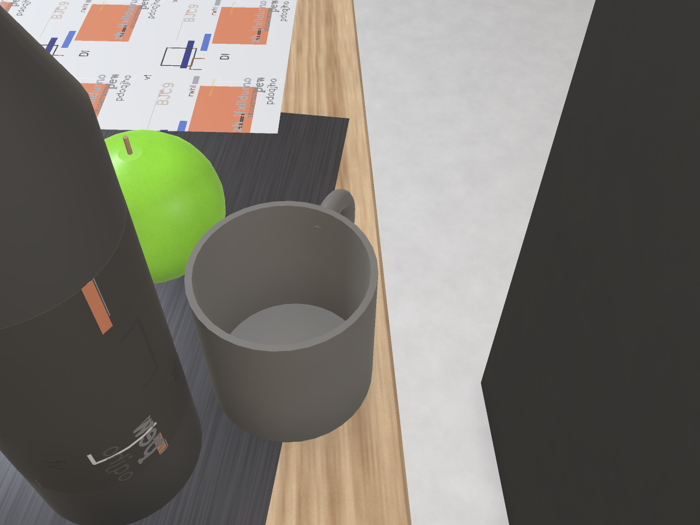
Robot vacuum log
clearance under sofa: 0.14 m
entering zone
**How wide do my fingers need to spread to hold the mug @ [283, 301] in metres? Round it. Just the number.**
0.08

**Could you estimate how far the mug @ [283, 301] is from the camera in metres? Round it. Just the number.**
0.37

